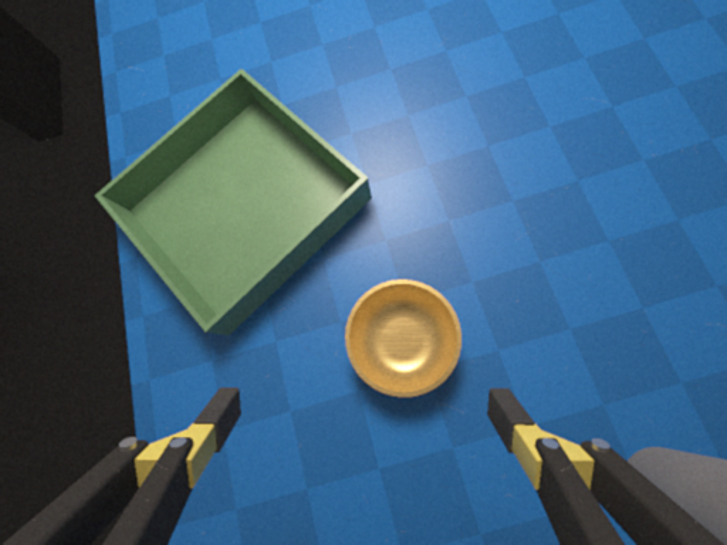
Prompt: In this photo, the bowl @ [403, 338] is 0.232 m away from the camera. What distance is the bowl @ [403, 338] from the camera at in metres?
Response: 0.232

